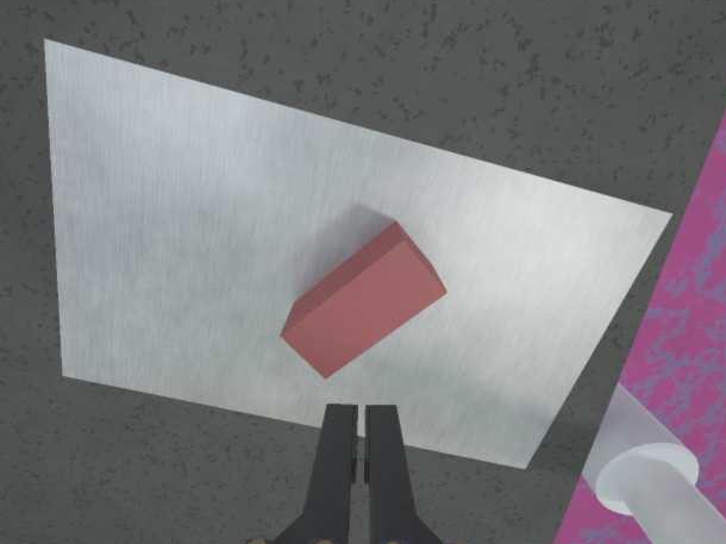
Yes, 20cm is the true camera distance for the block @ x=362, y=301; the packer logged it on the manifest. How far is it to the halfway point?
10cm
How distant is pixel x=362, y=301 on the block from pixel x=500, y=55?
about 15.8cm
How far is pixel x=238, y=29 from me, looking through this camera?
about 19.3cm
